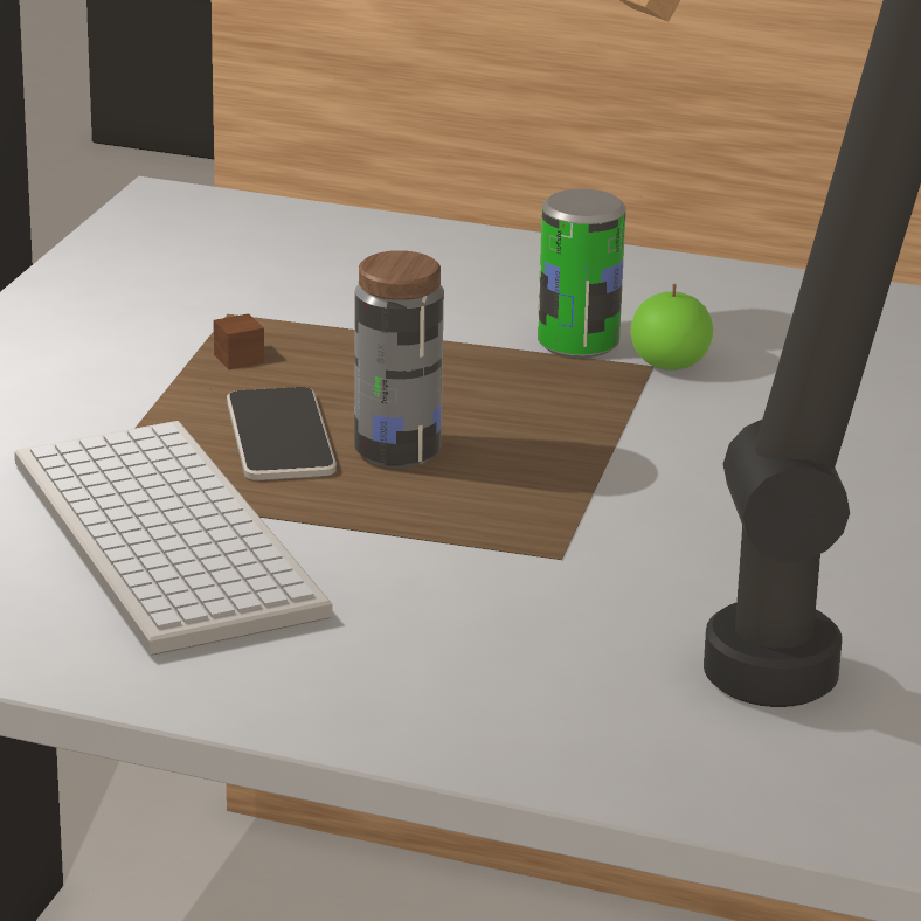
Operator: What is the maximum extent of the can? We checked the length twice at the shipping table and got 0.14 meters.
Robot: The answer is 0.14 meters.
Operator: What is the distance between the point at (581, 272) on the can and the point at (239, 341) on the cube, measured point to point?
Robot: 0.29 meters
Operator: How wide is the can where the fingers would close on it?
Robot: 0.07 meters
